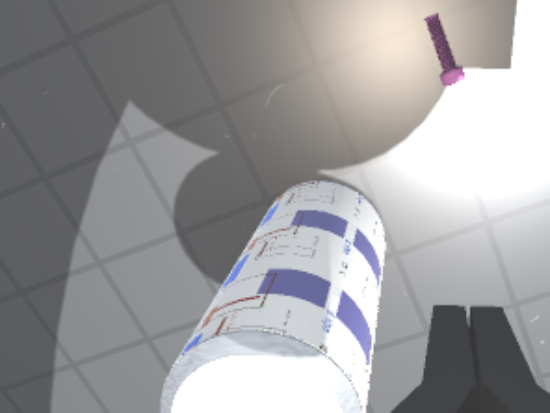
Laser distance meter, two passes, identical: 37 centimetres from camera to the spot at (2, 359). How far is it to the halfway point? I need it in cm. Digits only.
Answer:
18.5
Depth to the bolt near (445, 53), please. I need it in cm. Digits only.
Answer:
26.5
